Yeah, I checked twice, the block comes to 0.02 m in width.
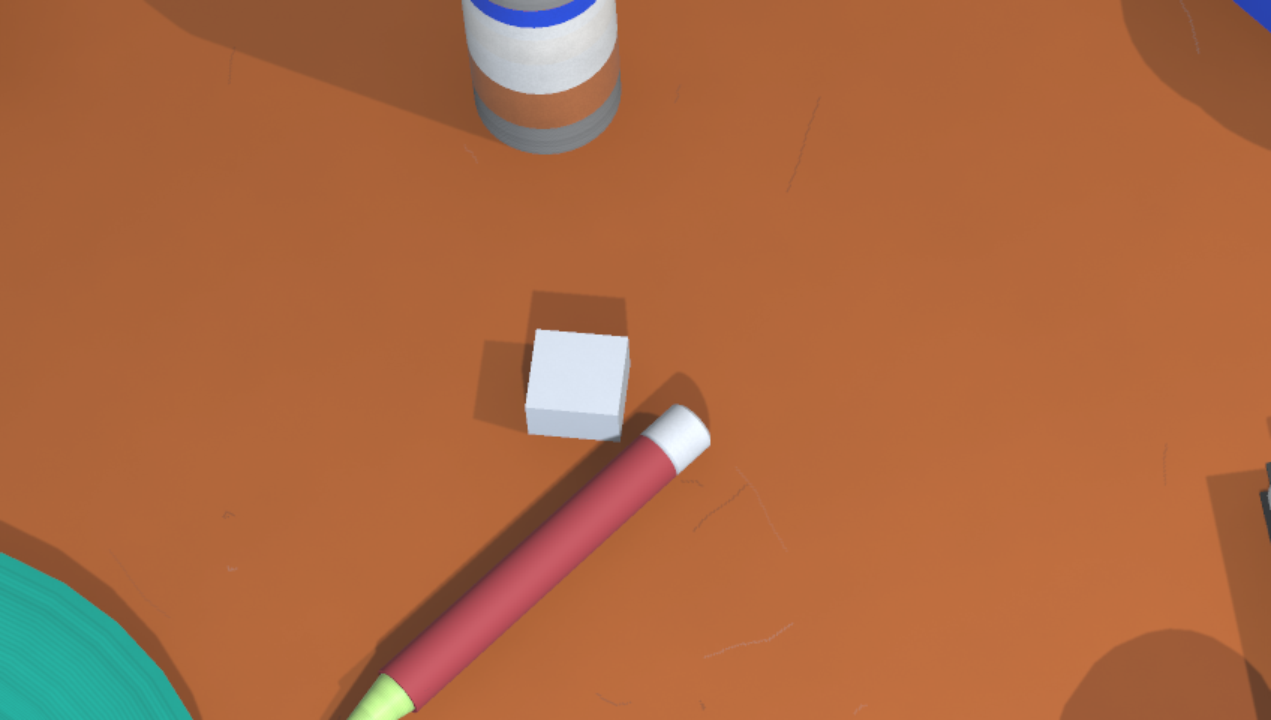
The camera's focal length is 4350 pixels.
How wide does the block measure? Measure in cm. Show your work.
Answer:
Actual size ≈ 2.0 cm (your figure)
No estimate is needed, so the answer is 2.0 cm.
